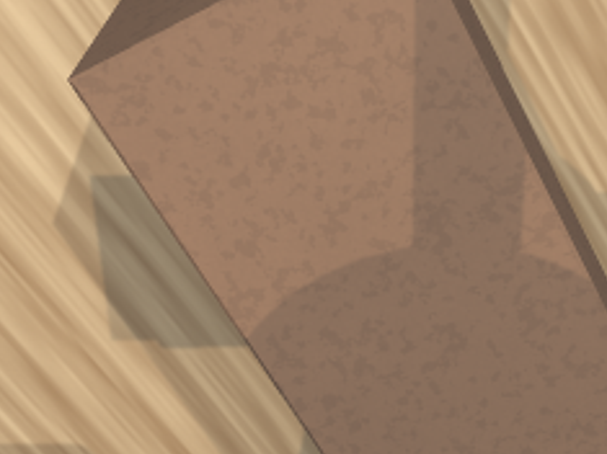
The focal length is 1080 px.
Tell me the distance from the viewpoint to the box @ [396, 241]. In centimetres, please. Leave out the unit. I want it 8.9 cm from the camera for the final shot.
14.7

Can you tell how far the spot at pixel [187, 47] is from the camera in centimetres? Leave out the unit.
13.5

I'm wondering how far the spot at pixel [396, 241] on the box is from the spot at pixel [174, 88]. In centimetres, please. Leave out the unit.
3.6

